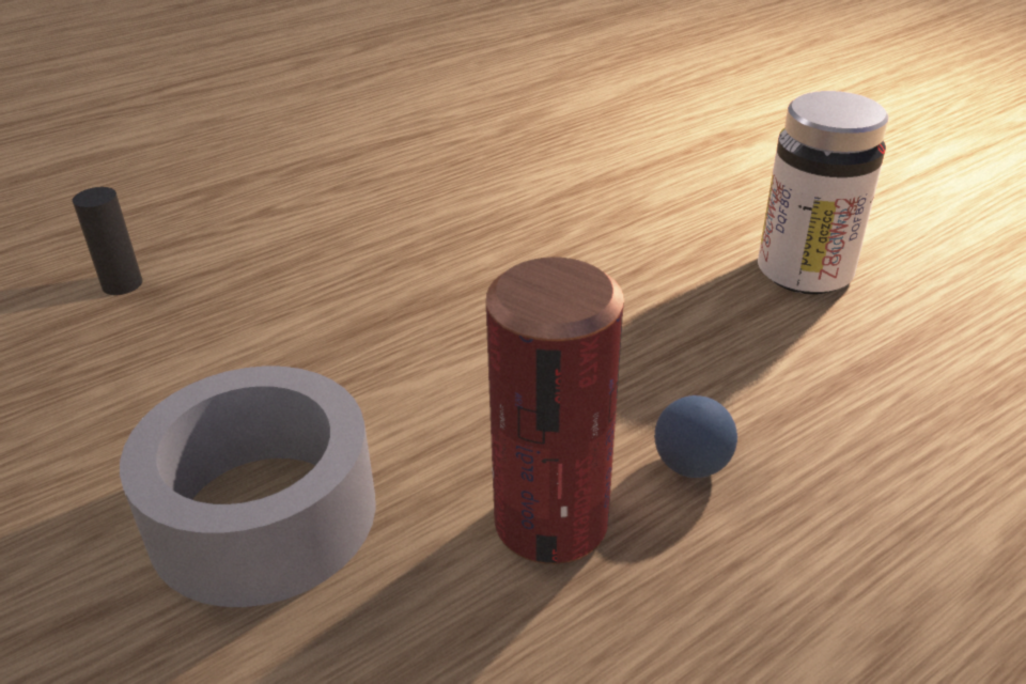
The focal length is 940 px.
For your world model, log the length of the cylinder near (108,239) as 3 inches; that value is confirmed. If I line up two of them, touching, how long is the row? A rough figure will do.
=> That would be 6 inches.
